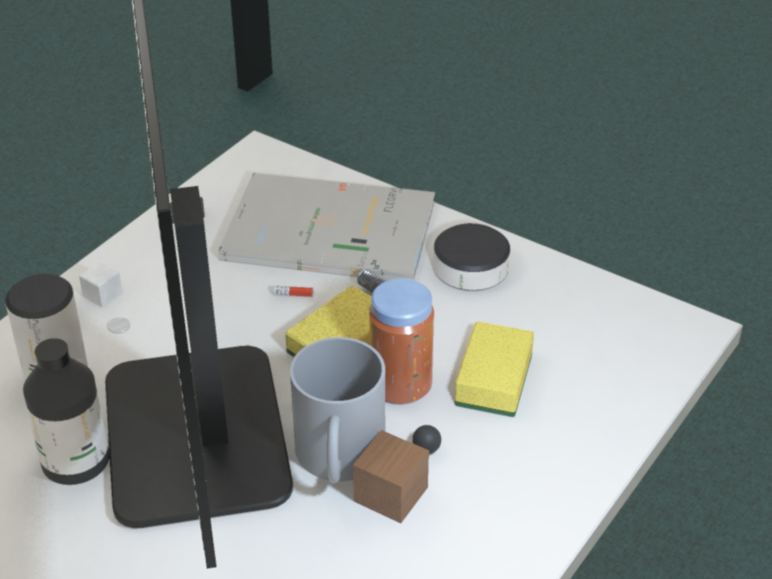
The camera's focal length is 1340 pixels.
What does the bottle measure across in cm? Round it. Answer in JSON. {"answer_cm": 6}
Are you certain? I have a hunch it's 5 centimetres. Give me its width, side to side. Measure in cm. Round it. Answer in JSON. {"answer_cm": 6}
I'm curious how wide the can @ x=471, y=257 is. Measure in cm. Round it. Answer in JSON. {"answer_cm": 8}
